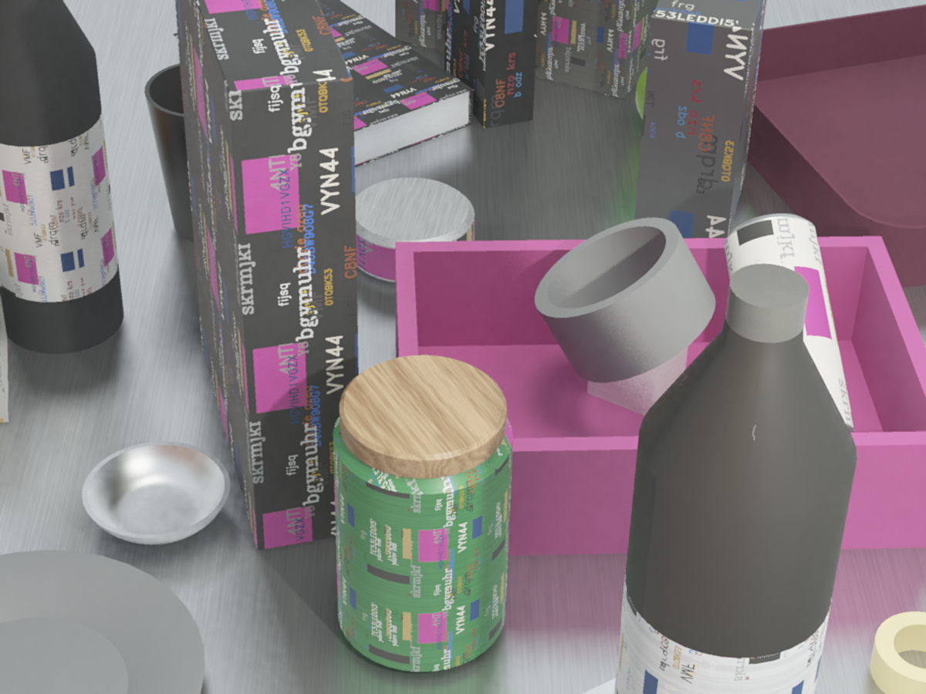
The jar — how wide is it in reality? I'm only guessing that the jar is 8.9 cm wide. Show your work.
Distance from the camera ~ 95.2 cm
Edges: (336, 513), (508, 513)
Span in pixels = 508 - 336 = 172 px
Focal length ~ 1920 px
True span = distance from the camera * span in pixels / focal length = 95.2 * 172 / 1920 = 8.5 cm
